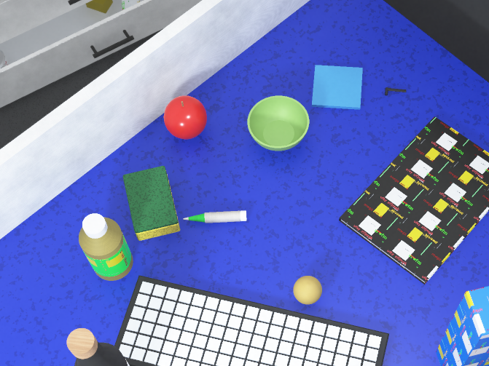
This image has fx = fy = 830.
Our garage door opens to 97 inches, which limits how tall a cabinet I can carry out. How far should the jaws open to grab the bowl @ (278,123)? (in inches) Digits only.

3.4

